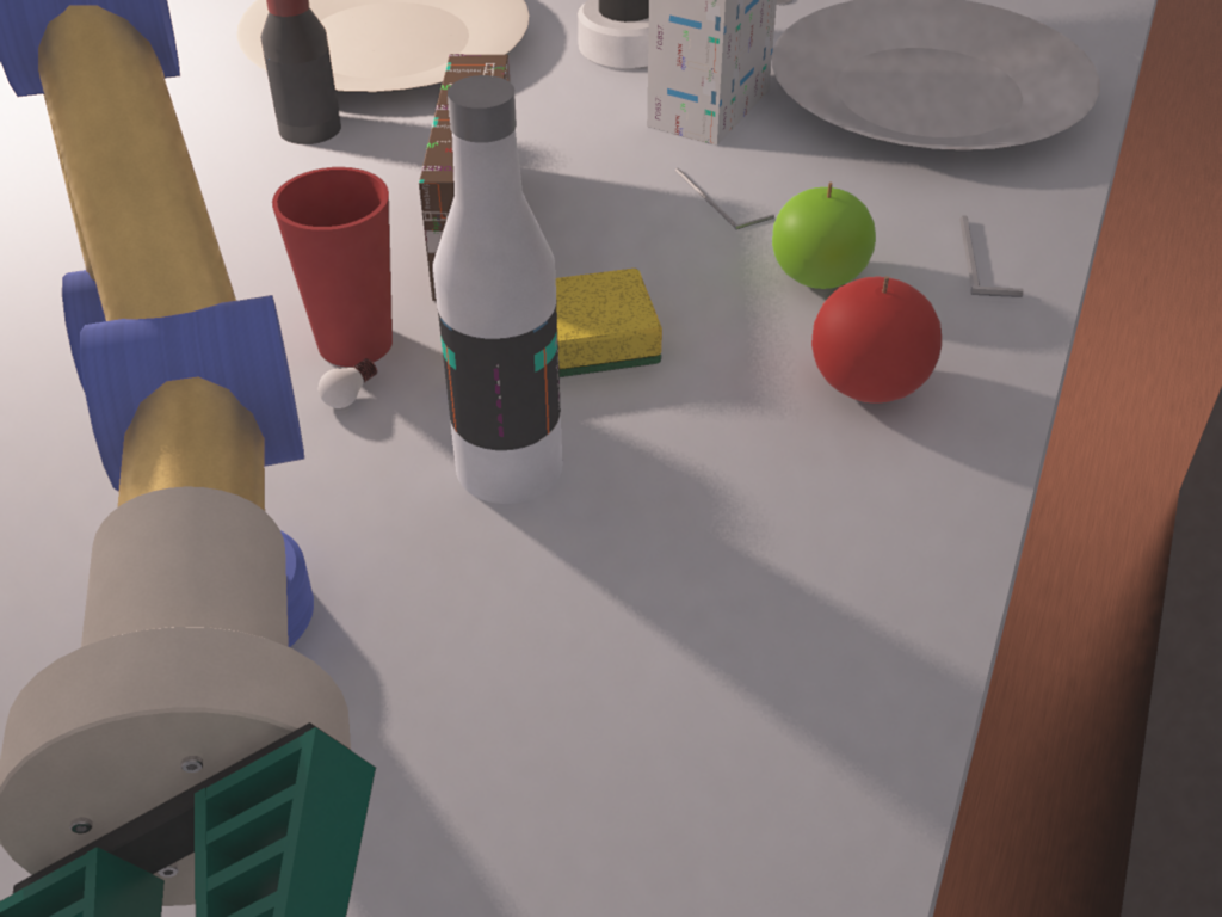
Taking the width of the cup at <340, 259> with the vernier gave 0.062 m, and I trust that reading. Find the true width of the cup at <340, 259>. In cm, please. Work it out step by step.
Real size = 6.2 cm, as given
There's nothing to calculate: the width is 6.2 cm.
